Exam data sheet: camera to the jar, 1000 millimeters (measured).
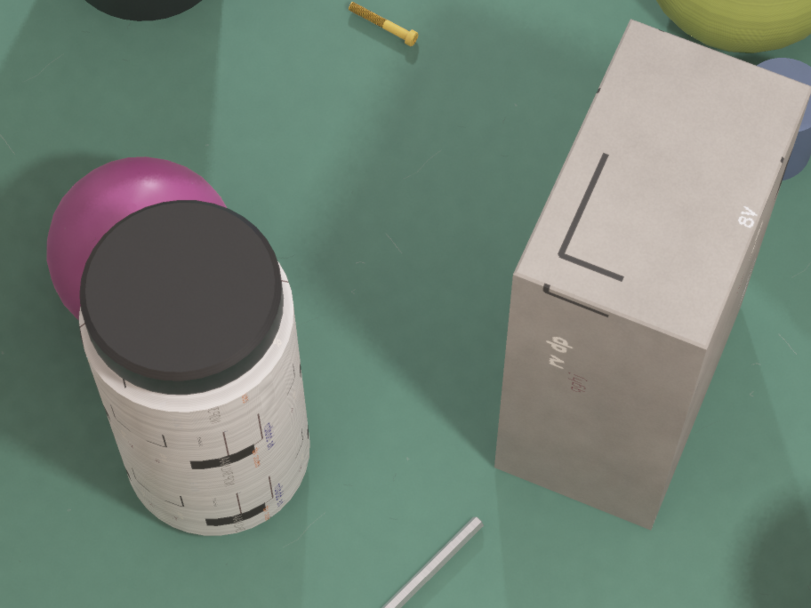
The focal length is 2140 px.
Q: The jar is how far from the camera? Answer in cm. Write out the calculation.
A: Depth ≈ 100.0 cm (as stated)
Answer: 100.0 cm
